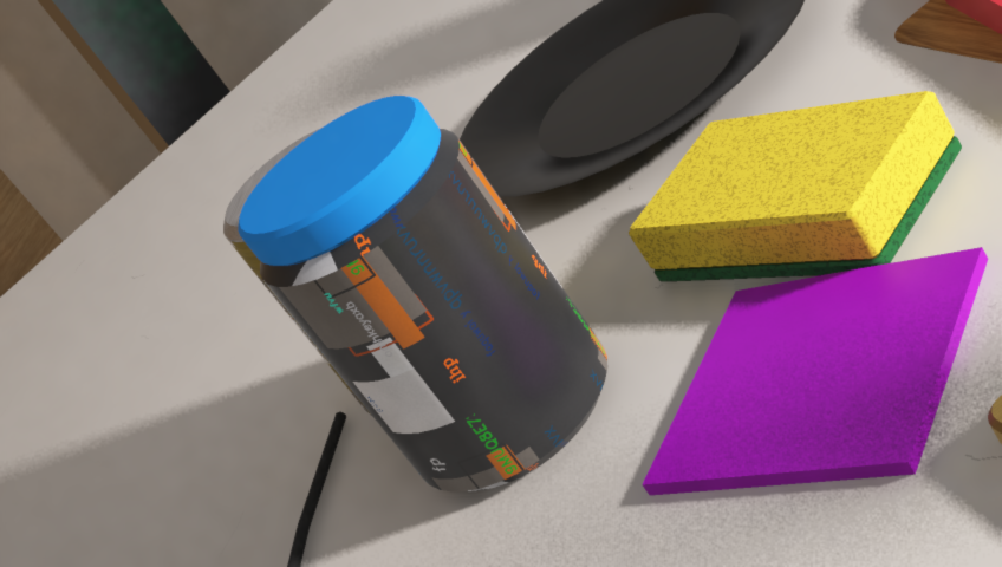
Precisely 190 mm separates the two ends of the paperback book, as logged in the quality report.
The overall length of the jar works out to 149 mm.
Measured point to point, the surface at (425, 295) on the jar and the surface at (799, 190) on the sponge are 144 mm apart.
